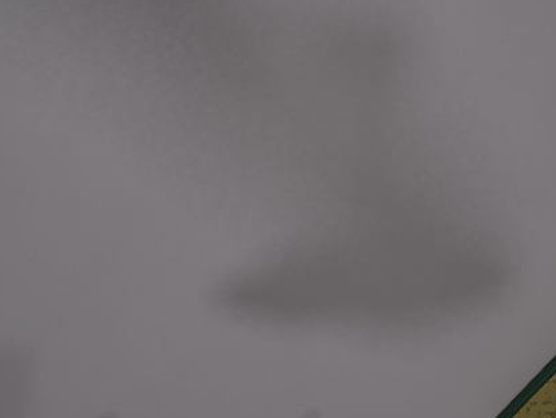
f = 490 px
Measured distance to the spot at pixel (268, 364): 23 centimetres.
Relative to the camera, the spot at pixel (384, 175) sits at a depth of 20.3 centimetres.
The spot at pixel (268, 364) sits 23 centimetres from the camera.
